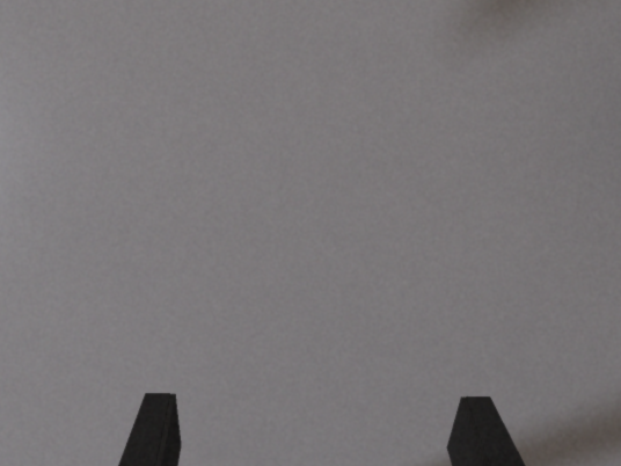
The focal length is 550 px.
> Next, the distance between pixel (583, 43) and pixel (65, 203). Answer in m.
0.202
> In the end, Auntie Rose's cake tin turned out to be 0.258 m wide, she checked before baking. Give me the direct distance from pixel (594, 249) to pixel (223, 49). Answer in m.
0.184
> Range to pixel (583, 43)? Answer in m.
0.198
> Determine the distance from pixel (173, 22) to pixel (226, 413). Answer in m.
0.202
